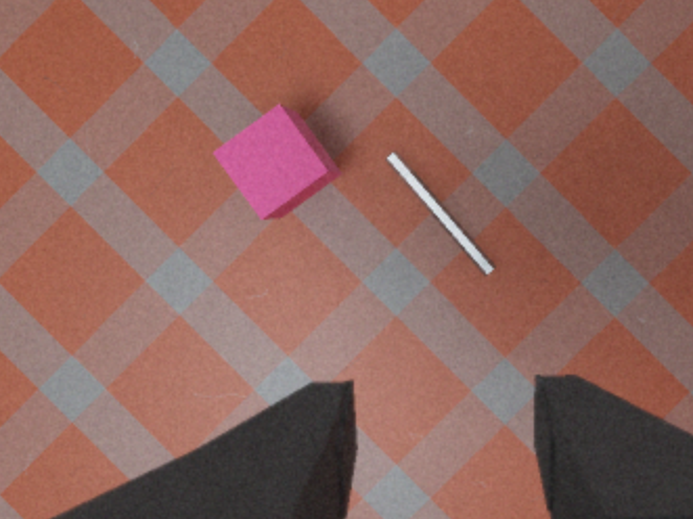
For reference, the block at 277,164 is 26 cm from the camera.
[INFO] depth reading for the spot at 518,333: 28 cm
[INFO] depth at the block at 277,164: 26 cm
